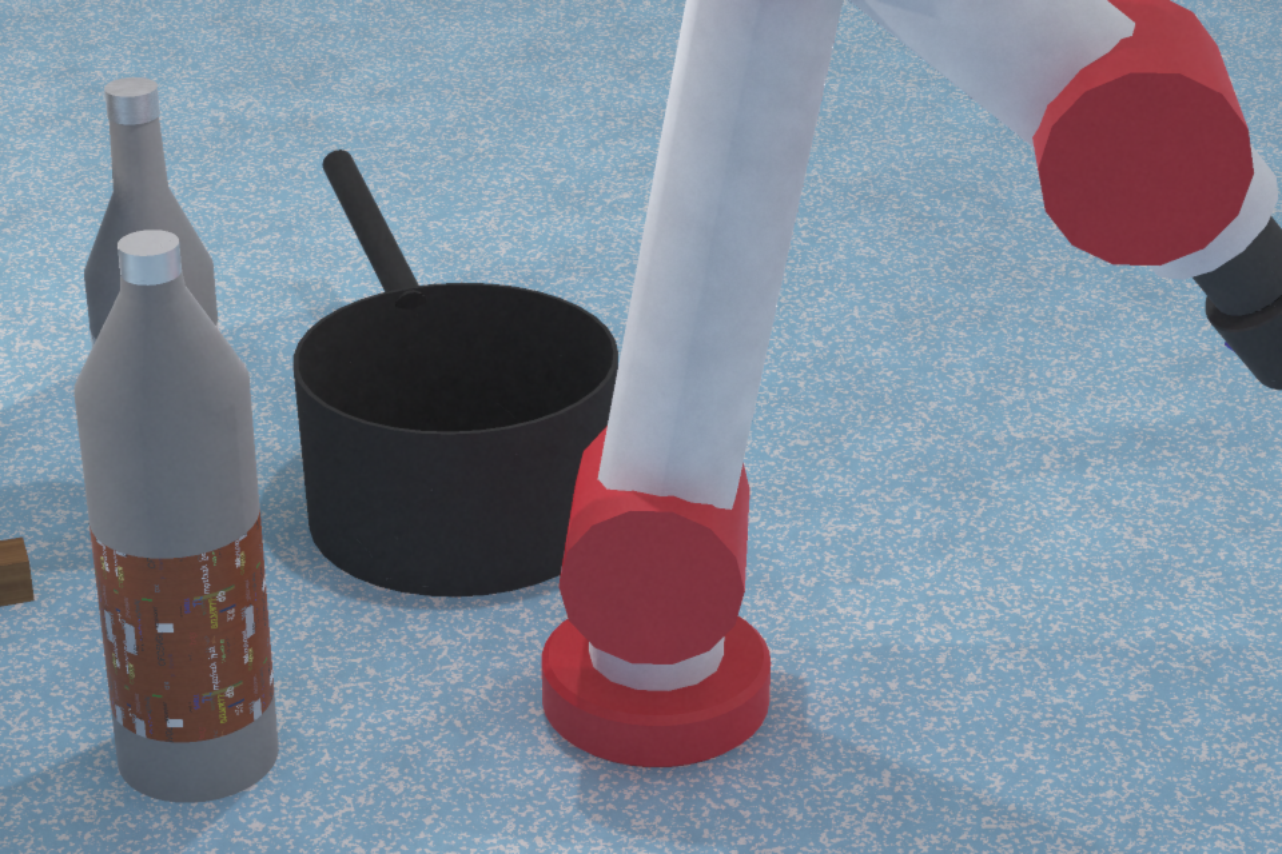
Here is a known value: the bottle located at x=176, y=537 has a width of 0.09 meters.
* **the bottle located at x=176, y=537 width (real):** 0.09 meters
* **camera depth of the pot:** 1.79 meters
